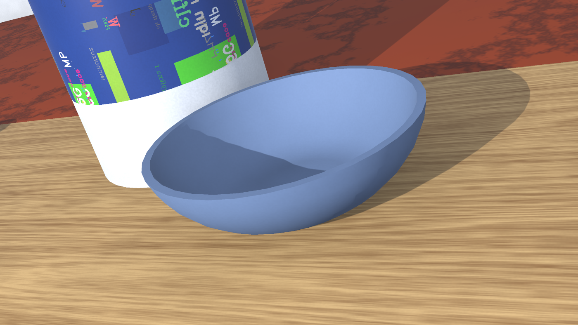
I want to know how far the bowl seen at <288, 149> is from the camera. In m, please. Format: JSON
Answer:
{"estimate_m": 0.266}
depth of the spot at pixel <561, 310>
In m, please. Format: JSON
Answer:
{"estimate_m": 0.156}
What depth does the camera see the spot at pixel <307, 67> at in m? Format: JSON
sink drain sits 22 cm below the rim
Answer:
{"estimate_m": 0.379}
